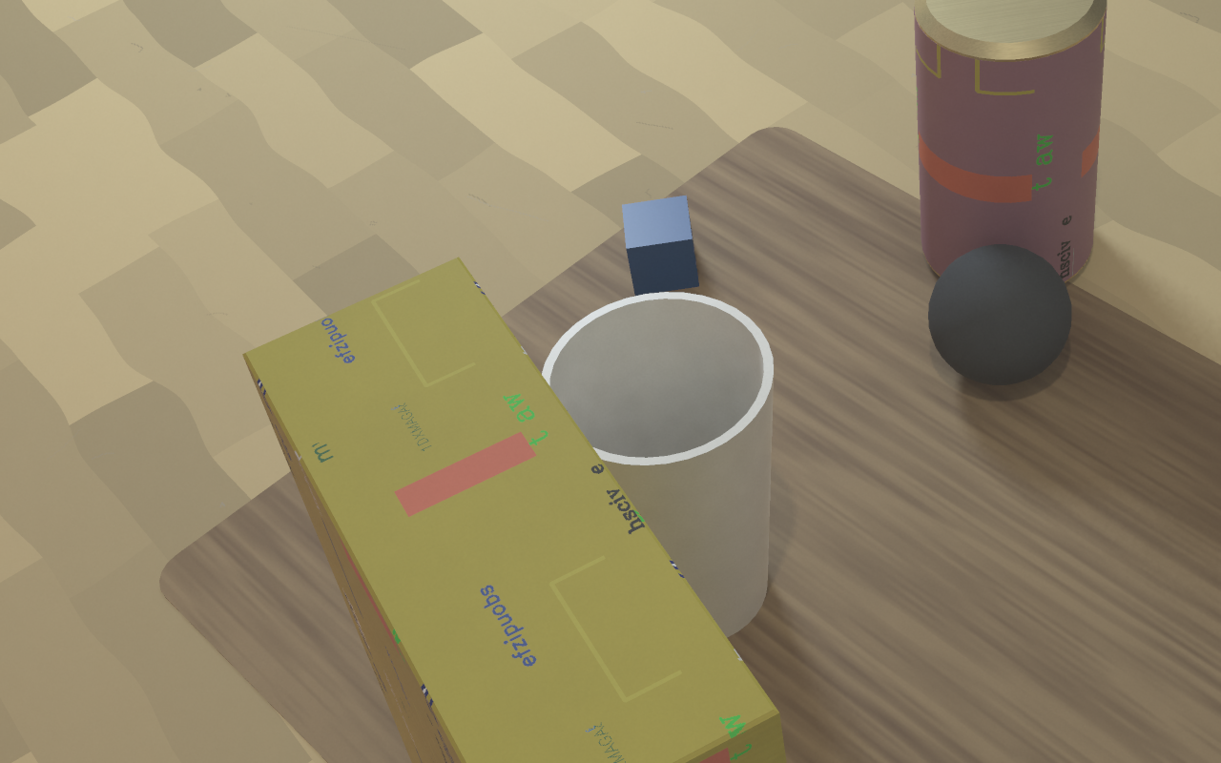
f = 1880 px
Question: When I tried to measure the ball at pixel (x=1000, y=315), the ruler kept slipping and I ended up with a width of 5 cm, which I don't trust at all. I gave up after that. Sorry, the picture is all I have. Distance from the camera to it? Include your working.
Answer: Real size ≈ 5.0 cm
Opposite edges: (928, 314), (1071, 314)
Size in the image = 1071 - 928 = 143 px
Distance from the camera = focal length × real size / size in the image = 1880 × 5.0 / 143 = 65.7 cm
